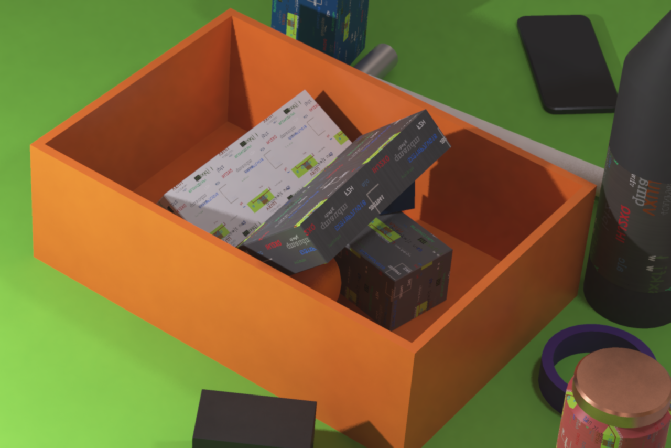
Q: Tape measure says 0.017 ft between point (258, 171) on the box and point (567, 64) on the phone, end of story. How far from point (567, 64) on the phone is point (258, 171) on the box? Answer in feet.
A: I think there's been a mix-up: it looks like 1.3 ft, not 0.017 ft.
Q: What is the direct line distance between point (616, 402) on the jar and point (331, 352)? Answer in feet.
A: Close to 0.7 ft.
